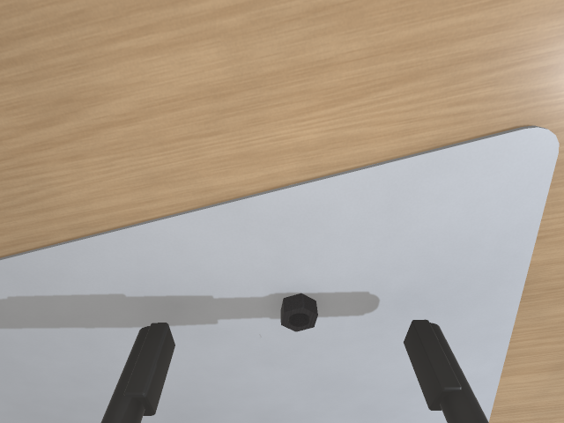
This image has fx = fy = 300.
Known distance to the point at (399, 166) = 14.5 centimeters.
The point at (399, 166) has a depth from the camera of 14.5 centimeters.
